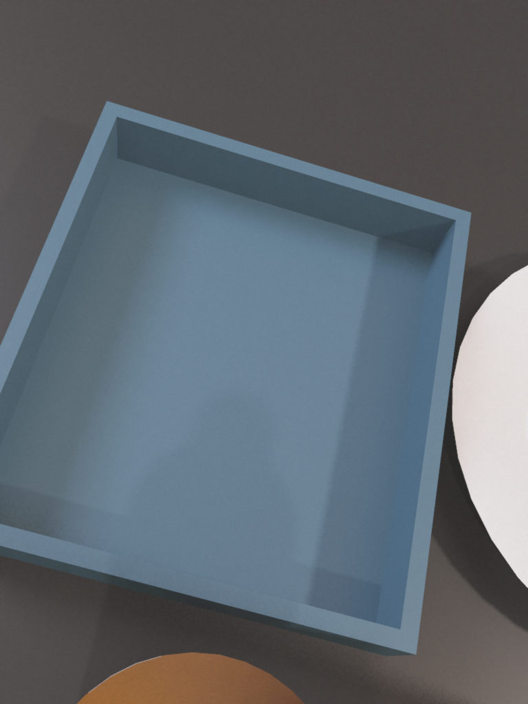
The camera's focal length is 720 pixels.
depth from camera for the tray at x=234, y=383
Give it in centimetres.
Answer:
30.5 centimetres
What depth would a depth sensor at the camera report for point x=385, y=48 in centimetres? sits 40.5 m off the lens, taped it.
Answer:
That 40.5 m doesn't fit this picture. I'd estimate 40.5 centimetres.
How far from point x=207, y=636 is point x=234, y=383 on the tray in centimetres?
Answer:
10 centimetres
